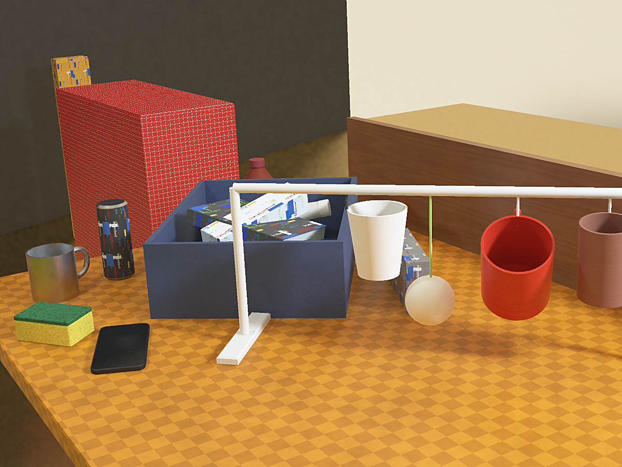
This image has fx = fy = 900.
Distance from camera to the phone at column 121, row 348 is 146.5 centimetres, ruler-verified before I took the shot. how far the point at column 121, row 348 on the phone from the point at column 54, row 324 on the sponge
13 centimetres

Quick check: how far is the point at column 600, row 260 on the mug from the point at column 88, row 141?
256 centimetres

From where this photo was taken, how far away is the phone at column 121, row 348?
Using the given value, 146.5 centimetres.

